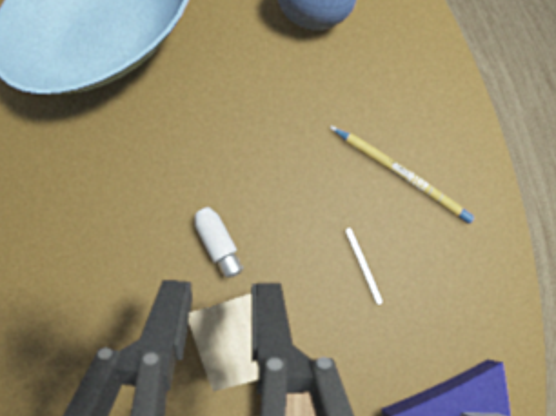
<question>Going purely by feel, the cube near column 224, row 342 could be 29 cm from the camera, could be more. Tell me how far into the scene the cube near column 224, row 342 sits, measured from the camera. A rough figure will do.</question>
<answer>19 cm</answer>
